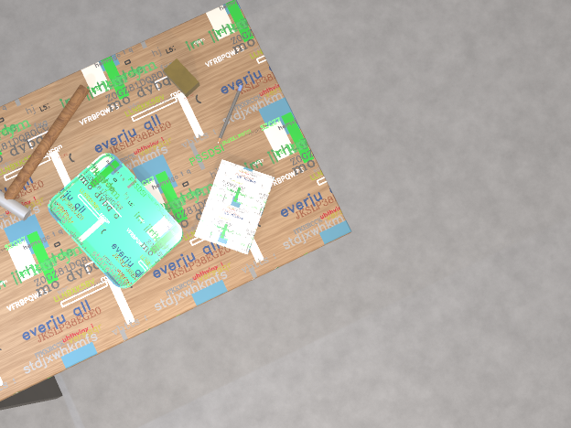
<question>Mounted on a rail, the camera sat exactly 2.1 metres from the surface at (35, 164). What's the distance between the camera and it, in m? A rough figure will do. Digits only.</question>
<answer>2.1</answer>
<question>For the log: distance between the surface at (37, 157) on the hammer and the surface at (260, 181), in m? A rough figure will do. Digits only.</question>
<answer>0.5</answer>
